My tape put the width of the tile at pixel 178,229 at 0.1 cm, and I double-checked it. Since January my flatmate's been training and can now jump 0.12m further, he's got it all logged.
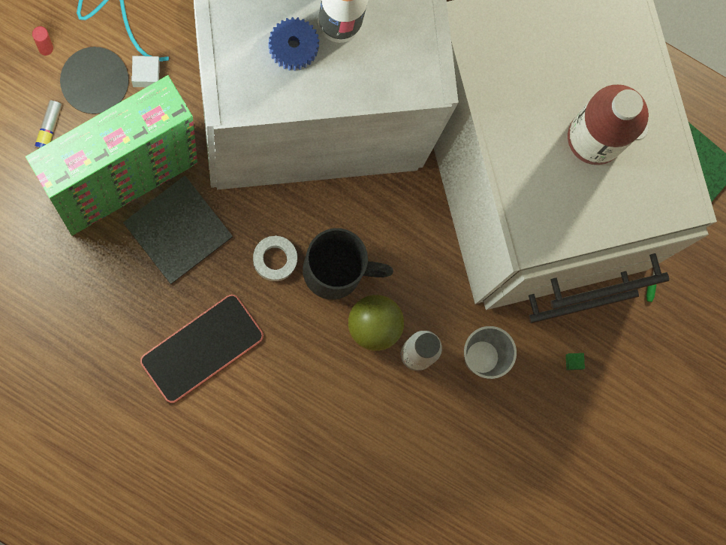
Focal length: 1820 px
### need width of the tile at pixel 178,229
0.1 cm can't be right. It looks like about 0.1m.

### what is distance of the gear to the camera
I'd estimate 2.01m.

